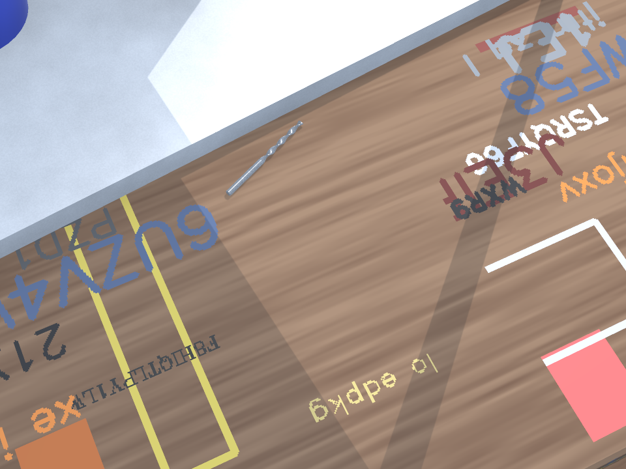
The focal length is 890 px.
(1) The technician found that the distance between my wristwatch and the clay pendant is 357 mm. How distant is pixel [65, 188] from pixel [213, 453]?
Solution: 137 mm
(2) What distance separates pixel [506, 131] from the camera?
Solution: 437 mm
